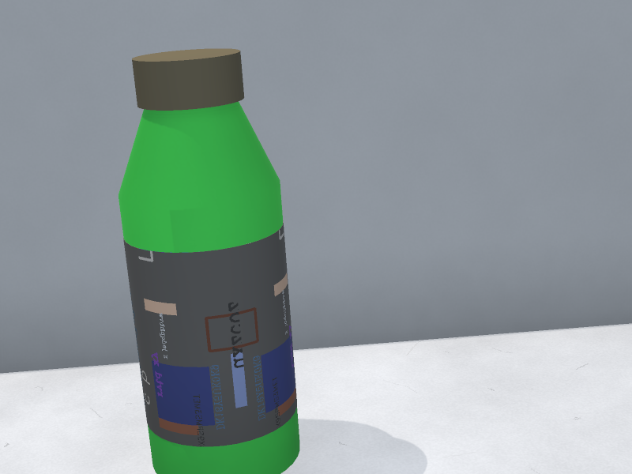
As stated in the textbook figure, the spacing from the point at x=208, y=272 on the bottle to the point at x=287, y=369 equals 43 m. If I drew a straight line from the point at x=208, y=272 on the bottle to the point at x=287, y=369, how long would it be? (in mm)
That 43 m doesn't fit this picture. I'd estimate 43 millimetres.

